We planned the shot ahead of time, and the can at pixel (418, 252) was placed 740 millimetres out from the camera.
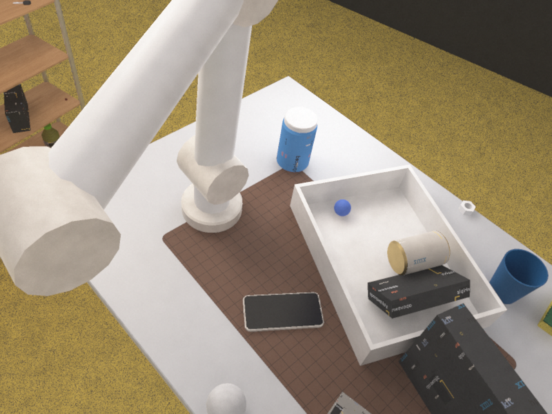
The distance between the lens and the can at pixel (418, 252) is 740 millimetres.
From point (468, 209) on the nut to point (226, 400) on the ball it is 573 millimetres.
